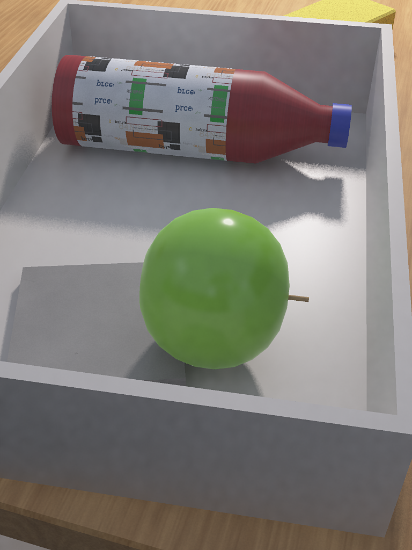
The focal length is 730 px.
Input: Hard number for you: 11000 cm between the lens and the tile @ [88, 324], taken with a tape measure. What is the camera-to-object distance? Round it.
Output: I think there's been a mix-up: it looks like 40 cm, not 11000 cm.
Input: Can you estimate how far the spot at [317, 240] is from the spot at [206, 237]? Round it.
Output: approximately 15 cm
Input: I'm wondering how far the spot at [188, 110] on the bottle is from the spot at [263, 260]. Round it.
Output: approximately 19 cm
